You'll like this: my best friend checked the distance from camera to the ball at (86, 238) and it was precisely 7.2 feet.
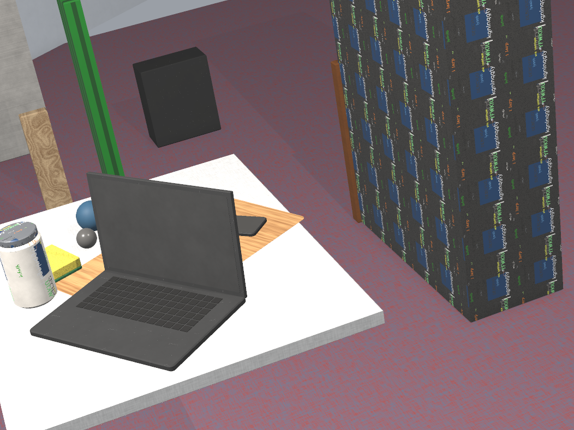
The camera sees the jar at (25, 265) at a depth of 6.5 feet.
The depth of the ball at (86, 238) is 7.2 feet.
